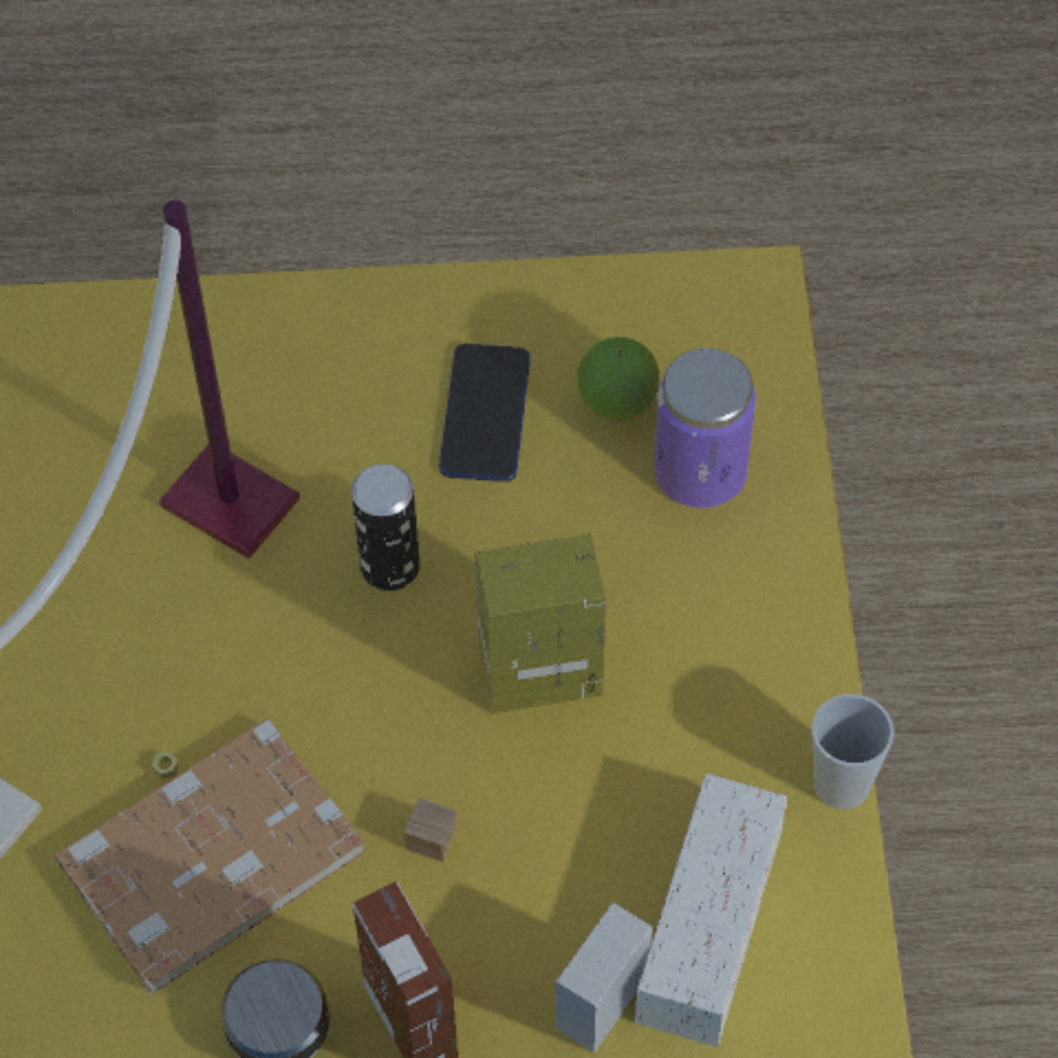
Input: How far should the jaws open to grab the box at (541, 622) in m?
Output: 0.1 m
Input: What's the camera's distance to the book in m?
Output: 2.24 m
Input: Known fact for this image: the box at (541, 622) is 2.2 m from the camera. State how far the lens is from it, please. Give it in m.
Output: 2.2 m
